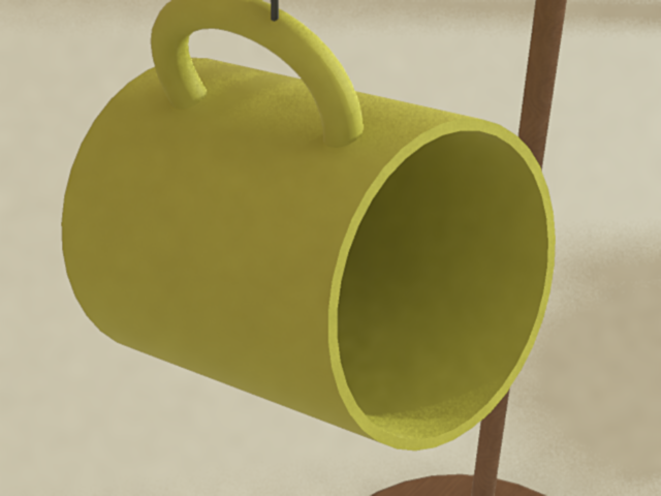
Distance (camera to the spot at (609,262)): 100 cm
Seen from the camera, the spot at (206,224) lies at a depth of 48 cm.
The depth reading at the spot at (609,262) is 100 cm.
